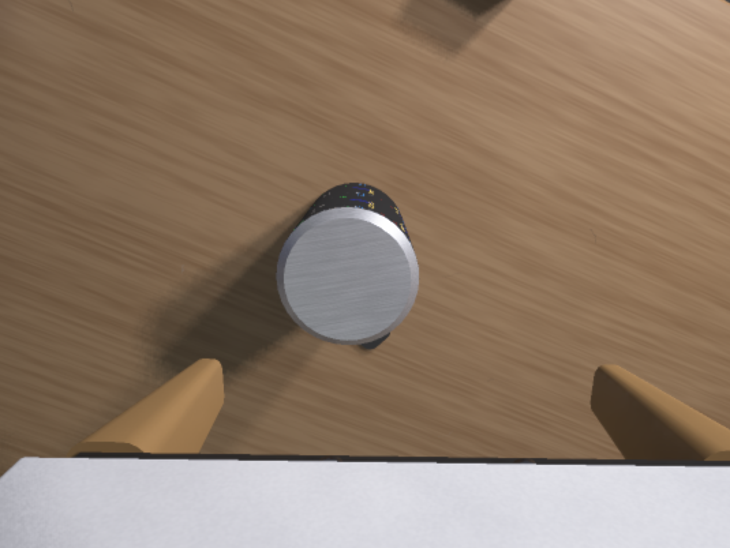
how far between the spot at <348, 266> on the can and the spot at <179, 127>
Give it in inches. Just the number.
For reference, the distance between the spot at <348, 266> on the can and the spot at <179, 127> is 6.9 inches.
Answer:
6.9
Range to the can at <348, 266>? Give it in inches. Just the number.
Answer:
9.7
